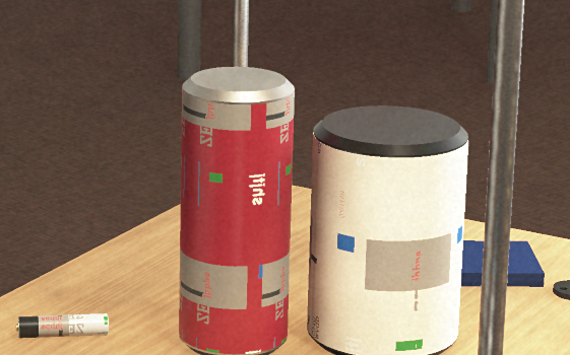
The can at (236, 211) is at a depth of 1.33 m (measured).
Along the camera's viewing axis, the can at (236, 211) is 1.33 m out.
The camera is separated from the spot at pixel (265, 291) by 1.35 m.
